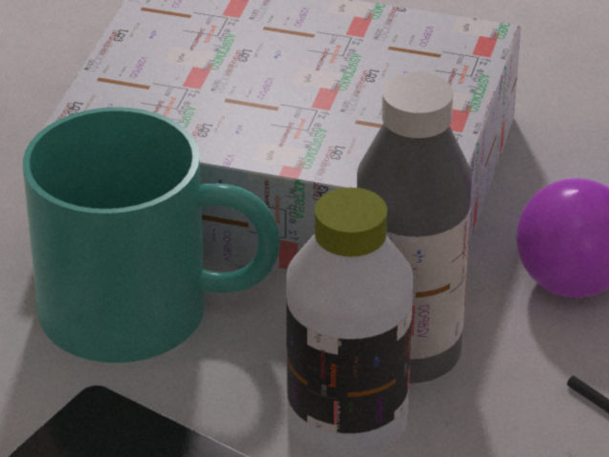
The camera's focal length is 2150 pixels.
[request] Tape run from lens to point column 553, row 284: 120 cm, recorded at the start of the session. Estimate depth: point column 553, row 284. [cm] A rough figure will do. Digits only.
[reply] 120
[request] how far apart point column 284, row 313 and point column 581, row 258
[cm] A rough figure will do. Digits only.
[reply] 17
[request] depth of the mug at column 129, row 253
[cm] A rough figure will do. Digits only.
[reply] 114
